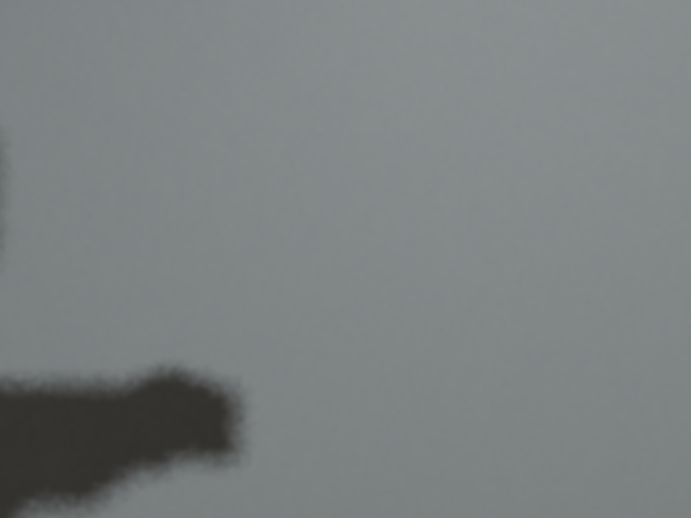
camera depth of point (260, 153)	29.3 cm.
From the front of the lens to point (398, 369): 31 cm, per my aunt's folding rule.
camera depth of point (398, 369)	31 cm.
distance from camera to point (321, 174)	29.4 cm.
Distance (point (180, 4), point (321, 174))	6.9 cm.
